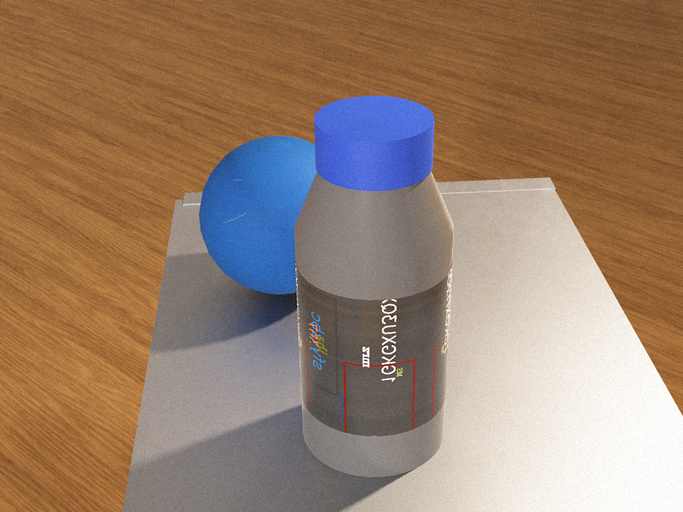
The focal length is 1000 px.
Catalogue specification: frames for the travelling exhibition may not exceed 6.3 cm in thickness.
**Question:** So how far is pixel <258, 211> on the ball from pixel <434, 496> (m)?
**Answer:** Approximately 0.112 meters

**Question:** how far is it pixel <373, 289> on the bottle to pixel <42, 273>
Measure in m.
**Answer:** Approximately 1.228 meters

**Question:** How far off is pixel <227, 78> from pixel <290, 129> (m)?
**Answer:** Approximately 0.309 meters

